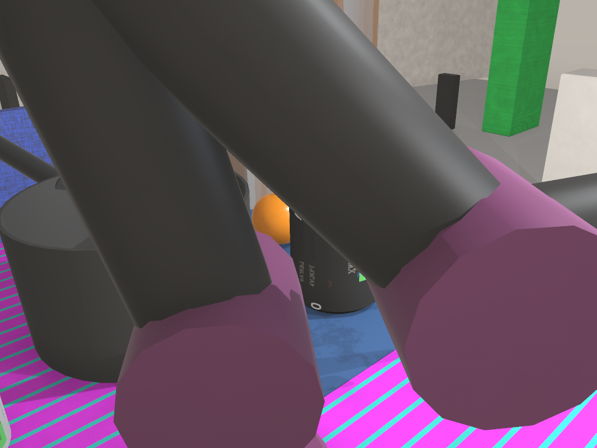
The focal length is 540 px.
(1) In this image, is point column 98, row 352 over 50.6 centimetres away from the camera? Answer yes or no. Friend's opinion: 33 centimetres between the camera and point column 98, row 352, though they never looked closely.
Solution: no
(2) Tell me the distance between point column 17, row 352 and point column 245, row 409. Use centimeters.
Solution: I get 31.7 centimetres.
